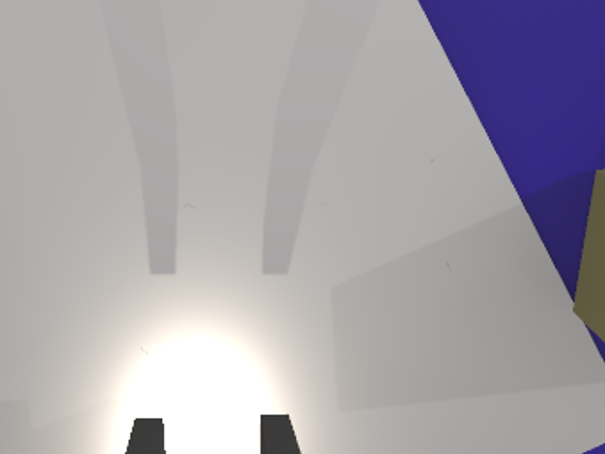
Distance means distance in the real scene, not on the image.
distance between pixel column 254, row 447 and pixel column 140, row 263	6.7 centimeters
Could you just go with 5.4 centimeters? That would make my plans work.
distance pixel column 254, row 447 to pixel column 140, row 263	6.7 centimeters
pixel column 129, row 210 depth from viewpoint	13.6 centimeters
